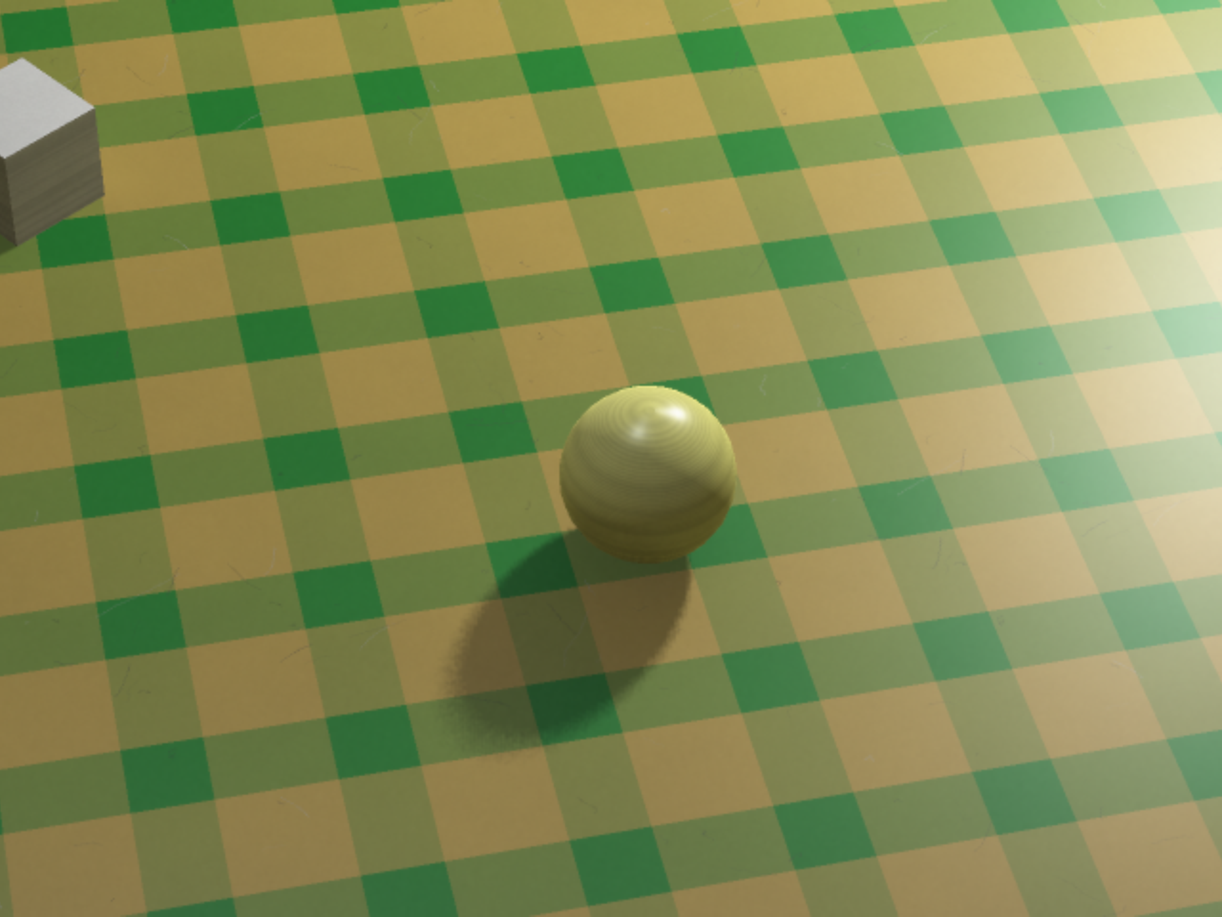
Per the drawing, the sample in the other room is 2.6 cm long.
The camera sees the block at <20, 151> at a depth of 79.8 cm.
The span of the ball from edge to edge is 3.9 cm.
